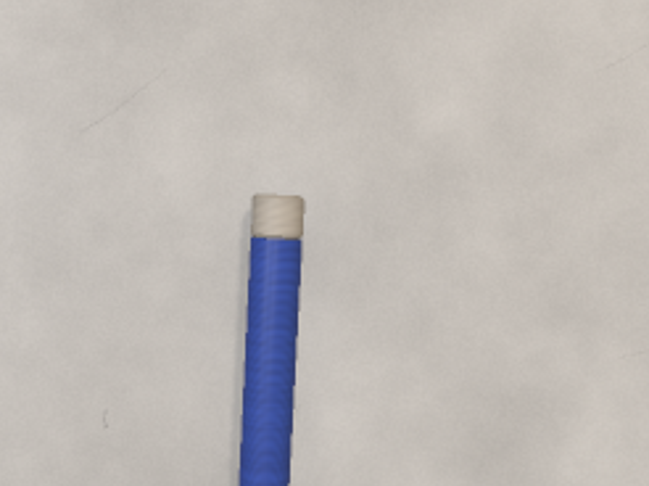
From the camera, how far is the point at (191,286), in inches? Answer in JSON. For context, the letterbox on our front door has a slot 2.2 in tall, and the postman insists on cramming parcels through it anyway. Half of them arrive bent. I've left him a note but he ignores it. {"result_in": 8.7}
